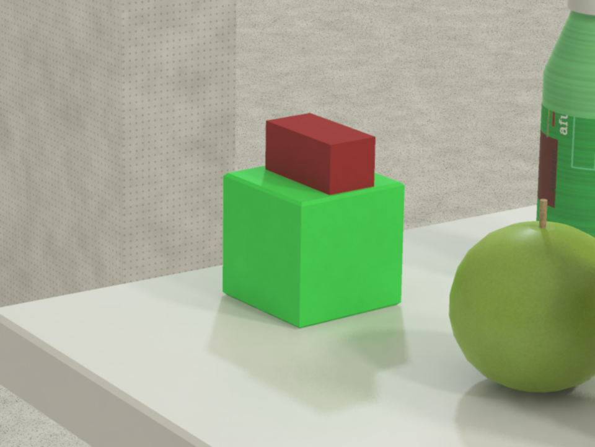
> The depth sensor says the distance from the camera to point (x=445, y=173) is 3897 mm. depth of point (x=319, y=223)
Depth: 837 mm.
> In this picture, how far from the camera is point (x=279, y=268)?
The camera is 847 mm from point (x=279, y=268).
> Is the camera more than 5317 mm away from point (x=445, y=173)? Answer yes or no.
no
